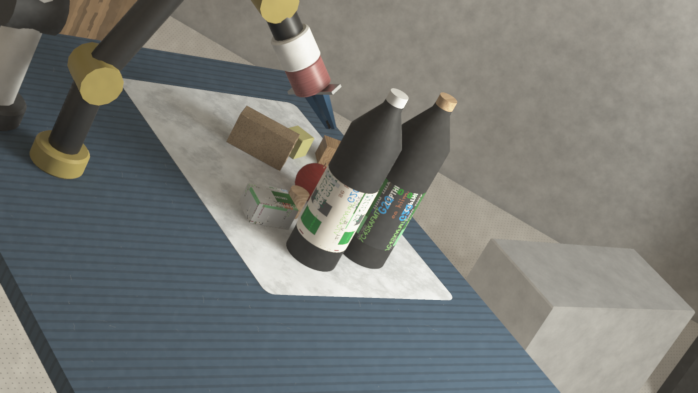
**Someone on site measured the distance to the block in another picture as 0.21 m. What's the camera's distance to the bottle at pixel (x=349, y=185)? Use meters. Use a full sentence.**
The distance from the camera to the bottle at pixel (x=349, y=185) is 2.14 m.

